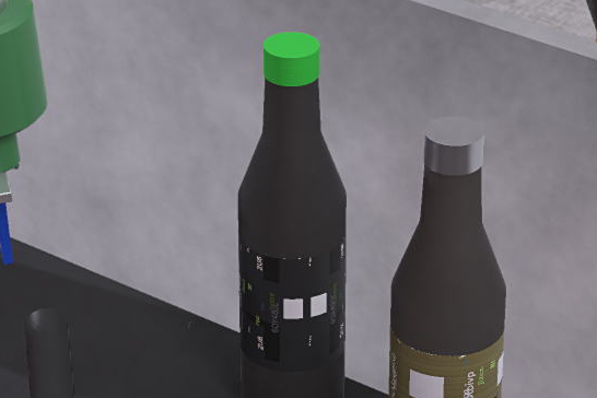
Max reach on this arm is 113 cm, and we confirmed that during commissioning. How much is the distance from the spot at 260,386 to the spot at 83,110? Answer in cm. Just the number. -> 45
